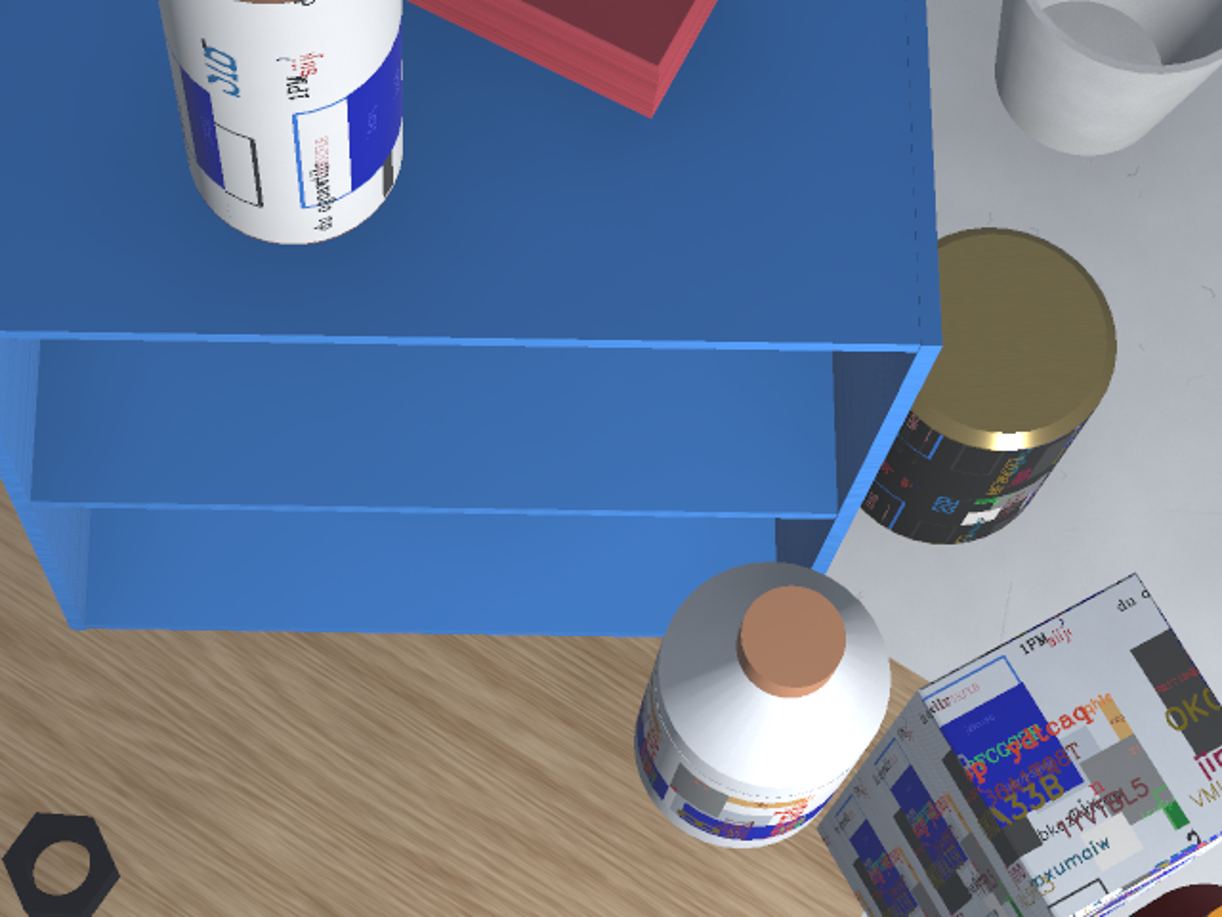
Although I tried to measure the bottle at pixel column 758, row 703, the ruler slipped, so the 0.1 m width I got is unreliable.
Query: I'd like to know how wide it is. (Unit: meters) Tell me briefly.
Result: 0.067 m wide.
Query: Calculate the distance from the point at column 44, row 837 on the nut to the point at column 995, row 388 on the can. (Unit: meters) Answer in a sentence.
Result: I'd say 0.336 m.
